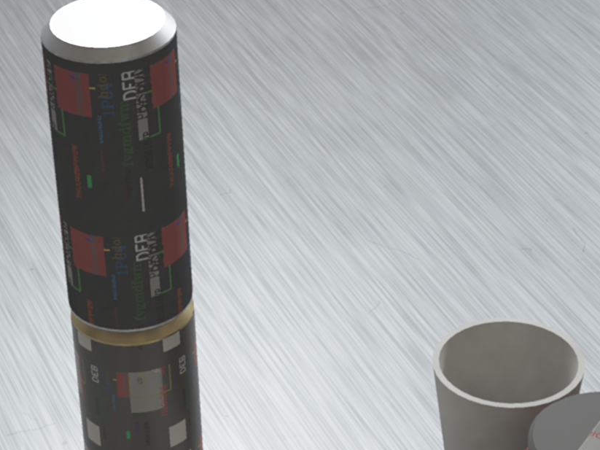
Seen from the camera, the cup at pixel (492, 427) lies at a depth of 93 centimeters.
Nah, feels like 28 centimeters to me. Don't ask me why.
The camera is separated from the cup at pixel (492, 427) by 93 centimeters.
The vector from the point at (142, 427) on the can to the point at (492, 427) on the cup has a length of 17 centimeters.
